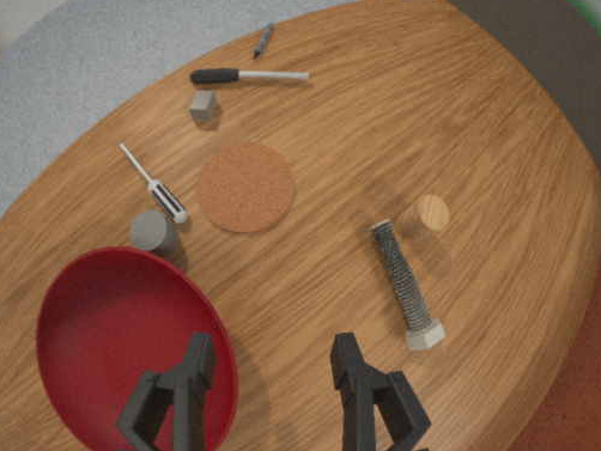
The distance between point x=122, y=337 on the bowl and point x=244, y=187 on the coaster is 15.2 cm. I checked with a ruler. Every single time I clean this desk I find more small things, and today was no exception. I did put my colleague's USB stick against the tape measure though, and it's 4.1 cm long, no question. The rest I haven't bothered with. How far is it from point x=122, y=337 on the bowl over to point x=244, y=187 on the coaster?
15.2 cm

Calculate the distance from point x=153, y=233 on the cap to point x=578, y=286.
About 48 cm

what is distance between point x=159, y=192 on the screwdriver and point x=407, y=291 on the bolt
About 19.6 cm

